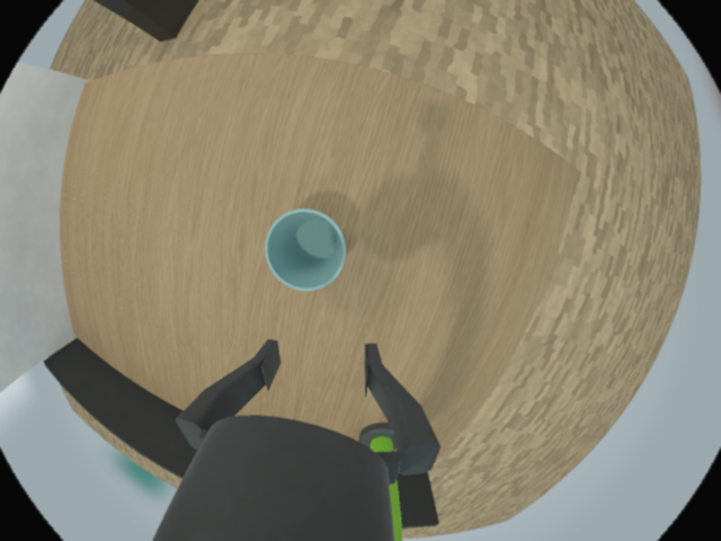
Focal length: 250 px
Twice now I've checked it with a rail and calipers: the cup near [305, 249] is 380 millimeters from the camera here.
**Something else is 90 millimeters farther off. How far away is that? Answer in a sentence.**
That would be 470 millimeters.

